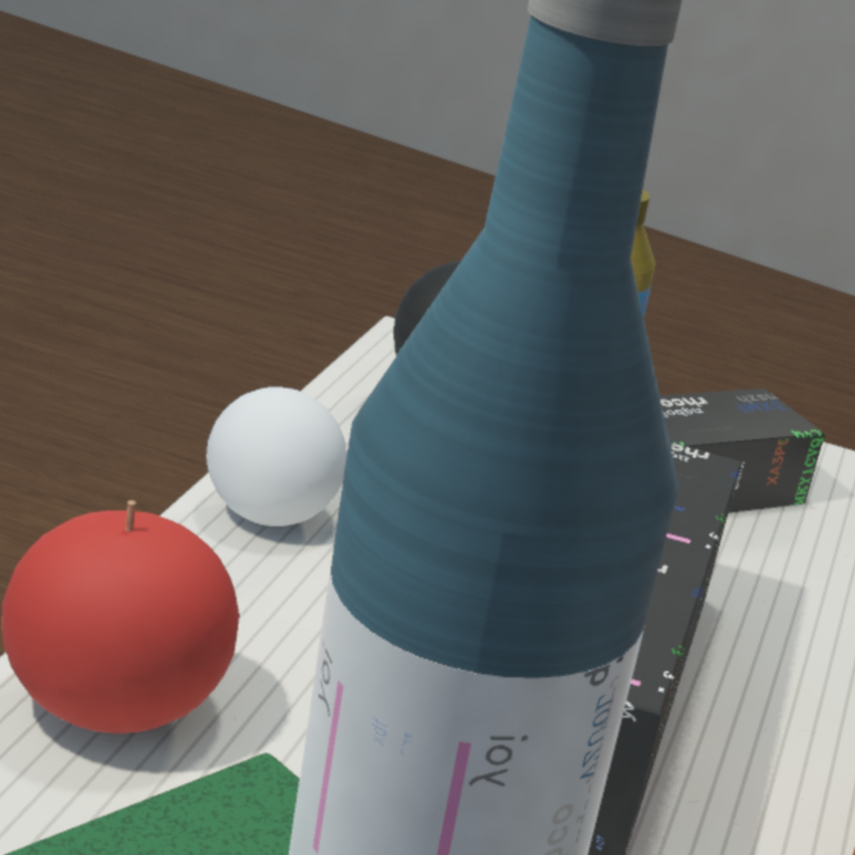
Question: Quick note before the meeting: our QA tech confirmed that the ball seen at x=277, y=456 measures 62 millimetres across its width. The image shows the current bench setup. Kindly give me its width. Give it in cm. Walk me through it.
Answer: Actual size ≈ 6.2 cm, as given
There's nothing to calculate: the width is 6.2 cm.
